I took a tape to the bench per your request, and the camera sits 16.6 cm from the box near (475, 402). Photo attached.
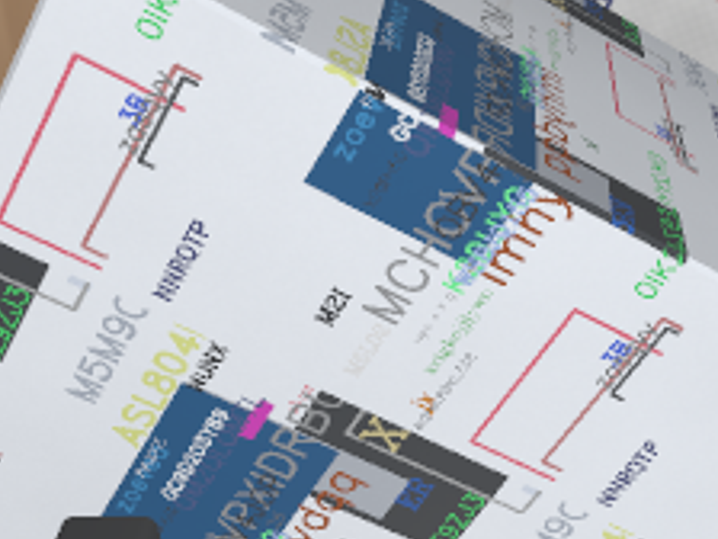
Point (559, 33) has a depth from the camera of 18.8 cm.
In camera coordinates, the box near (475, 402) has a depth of 16.6 cm.
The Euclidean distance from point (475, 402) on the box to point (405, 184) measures 3.5 cm.
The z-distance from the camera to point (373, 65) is 14.6 cm.
